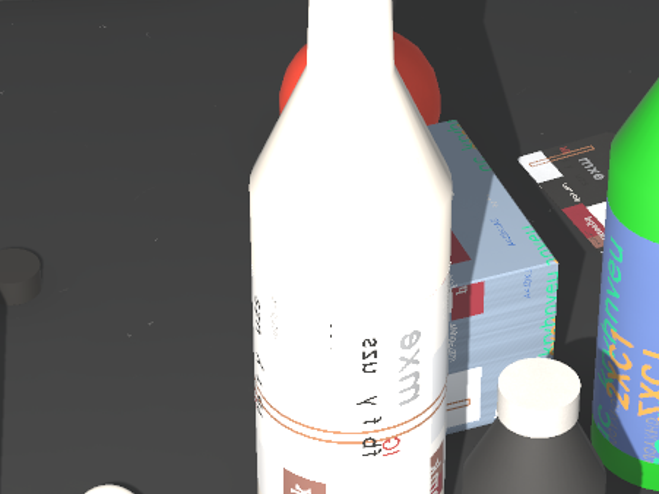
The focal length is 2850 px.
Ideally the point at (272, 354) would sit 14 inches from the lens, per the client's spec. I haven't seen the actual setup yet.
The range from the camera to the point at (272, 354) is 43 inches.
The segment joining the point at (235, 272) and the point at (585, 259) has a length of 6 inches.
